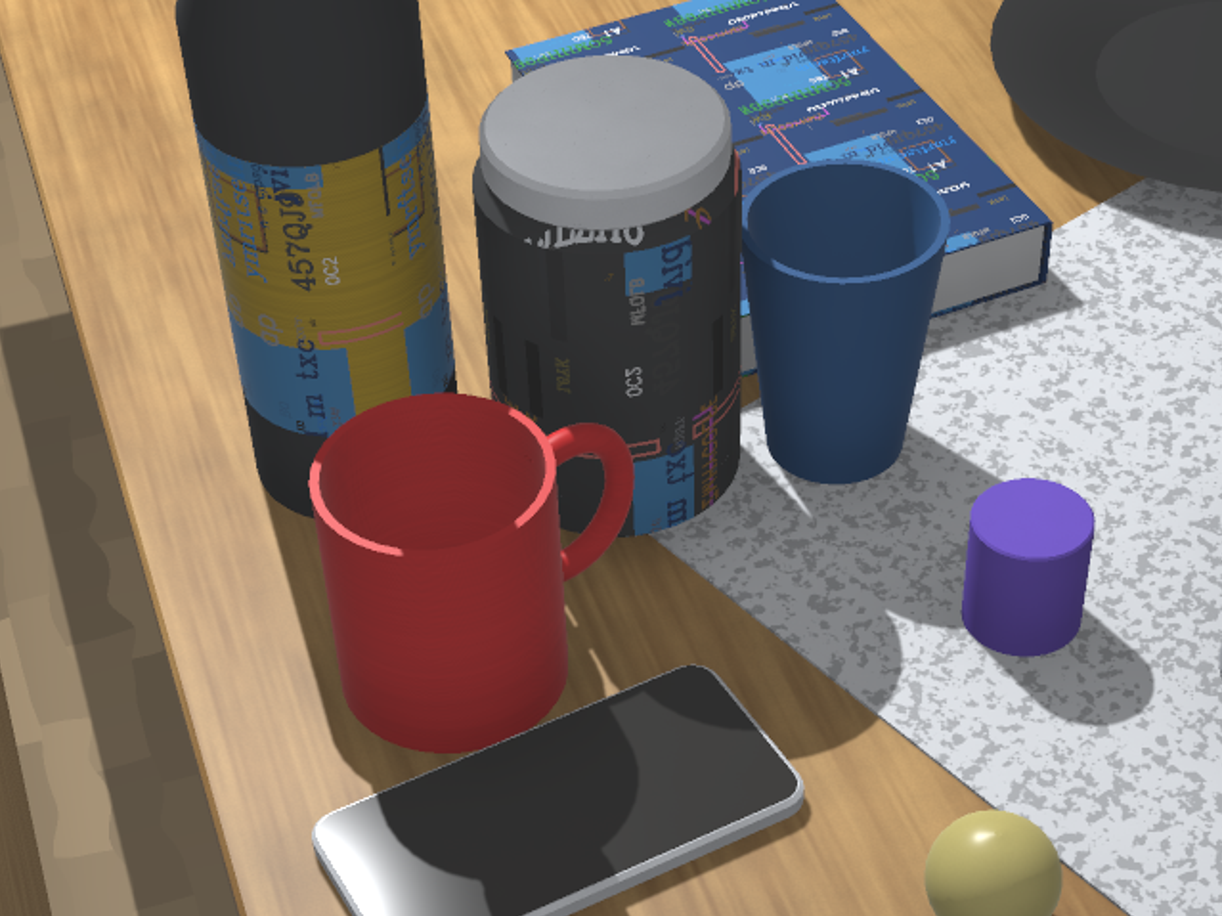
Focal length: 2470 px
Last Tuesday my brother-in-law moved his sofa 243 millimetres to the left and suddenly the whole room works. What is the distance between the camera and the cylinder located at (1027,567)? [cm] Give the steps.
True size ≈ 3.8 cm
Endpoints: (966, 561), (1087, 573)
Size in the image = sqrt((1087 - 966)^2 + (573 - 561)^2) = 122 px
Depth = focal length * true size / size in the image = 2470 * 3.8 / 122 = 76.9 cm
